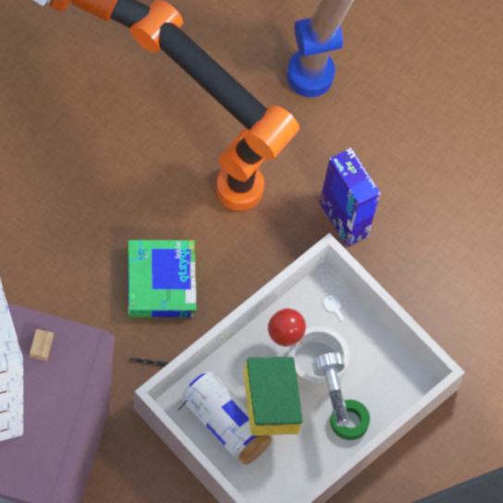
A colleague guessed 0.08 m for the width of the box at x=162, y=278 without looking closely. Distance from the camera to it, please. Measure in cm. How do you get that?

Physical span ≈ 10.2 cm
Edge pixels: (128, 278), (194, 278)
Span in the image = 194 − 128 = 66 px
Focal length ≈ 2840 px
Depth = focal length × physical span / span in the image = 2840 × 10.2 / 66 = 438.9 cm
